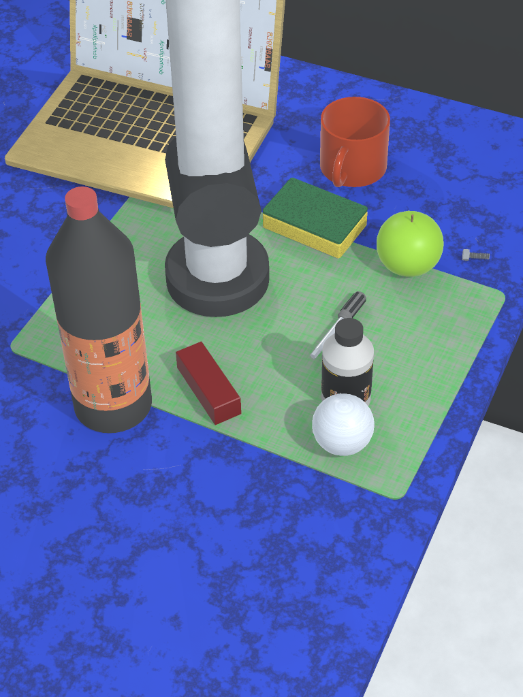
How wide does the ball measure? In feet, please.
Roughly 0.2 feet
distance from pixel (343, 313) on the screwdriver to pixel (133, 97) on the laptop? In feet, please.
Roughly 1.6 feet
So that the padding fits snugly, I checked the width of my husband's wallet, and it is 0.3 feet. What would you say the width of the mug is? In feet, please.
Roughly 0.3 feet
